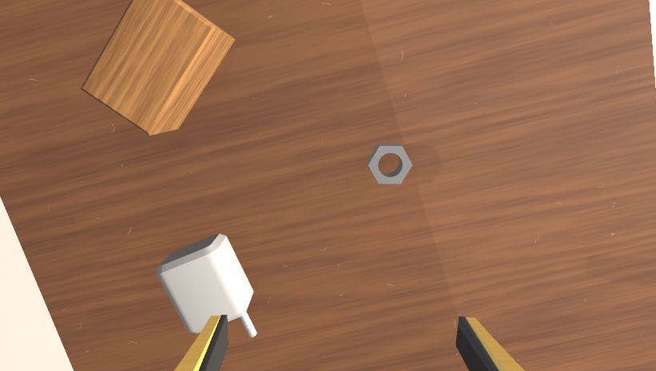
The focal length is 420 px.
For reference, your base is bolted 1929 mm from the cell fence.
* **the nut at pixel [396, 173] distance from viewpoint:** 212 mm.
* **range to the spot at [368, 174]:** 219 mm.
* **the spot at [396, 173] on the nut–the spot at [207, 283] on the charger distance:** 109 mm.
